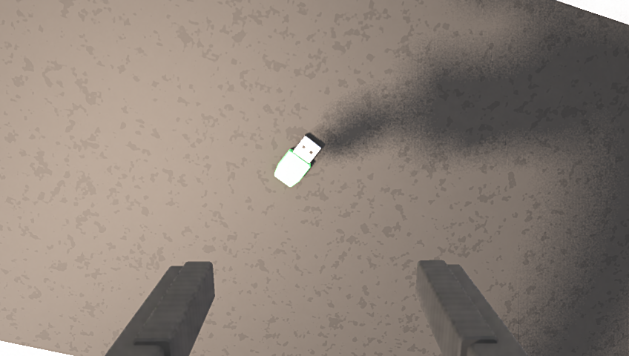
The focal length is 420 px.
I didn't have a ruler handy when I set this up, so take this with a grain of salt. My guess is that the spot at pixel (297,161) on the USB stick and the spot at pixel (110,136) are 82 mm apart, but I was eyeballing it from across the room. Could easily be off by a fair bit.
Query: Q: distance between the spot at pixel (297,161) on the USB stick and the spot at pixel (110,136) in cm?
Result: approximately 10.9 cm
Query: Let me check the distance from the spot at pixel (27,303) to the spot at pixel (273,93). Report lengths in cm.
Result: approximately 21 cm
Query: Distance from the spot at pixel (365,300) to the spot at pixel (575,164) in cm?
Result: approximately 15.6 cm
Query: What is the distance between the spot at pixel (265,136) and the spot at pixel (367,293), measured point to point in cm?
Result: approximately 12.3 cm
